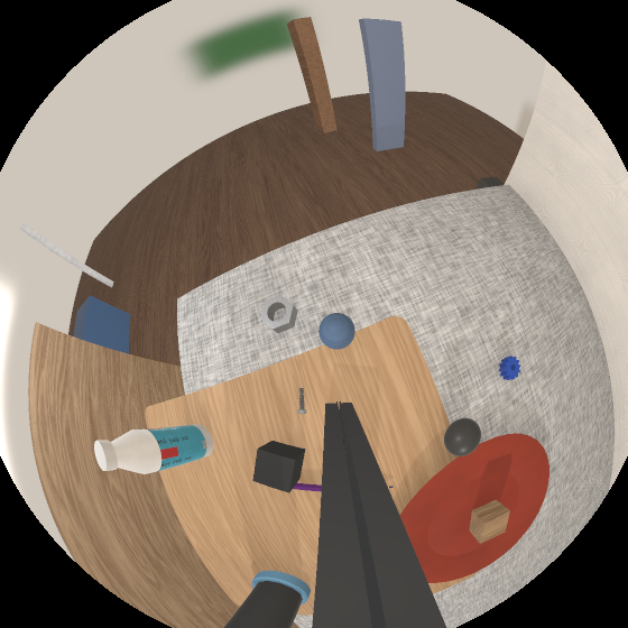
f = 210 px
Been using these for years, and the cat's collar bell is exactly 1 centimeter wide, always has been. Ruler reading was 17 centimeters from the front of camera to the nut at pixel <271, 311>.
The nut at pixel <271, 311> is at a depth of 17 centimeters.
